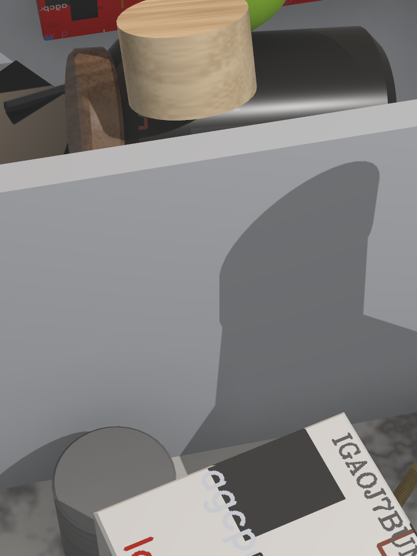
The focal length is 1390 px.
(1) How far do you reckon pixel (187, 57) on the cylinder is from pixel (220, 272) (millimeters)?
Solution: 85 mm
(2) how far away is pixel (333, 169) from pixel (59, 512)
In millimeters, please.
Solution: 156 mm
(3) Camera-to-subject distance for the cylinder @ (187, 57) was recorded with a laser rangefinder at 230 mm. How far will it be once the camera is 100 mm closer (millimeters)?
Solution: 130 mm
